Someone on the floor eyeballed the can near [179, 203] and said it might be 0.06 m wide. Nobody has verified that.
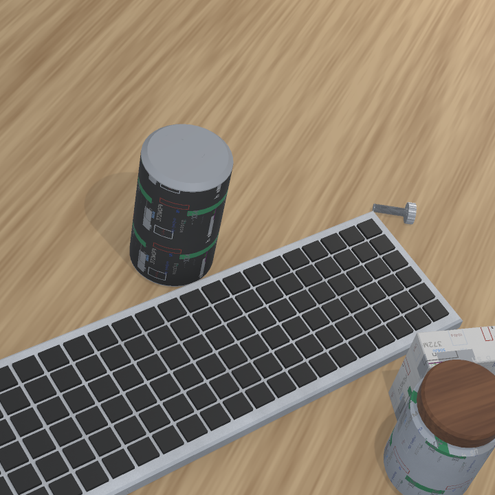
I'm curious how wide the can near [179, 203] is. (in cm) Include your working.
Depth ≈ 80.8 cm
Endpoints: (135, 196), (222, 214)
Size in the image = √((222 - 135)² + (214 - 196)²) = 89 px
Focal length ≈ 1100 px
True size = depth × size in the image / focal length = 80.8 × 89 / 1100 = 6.5 cm
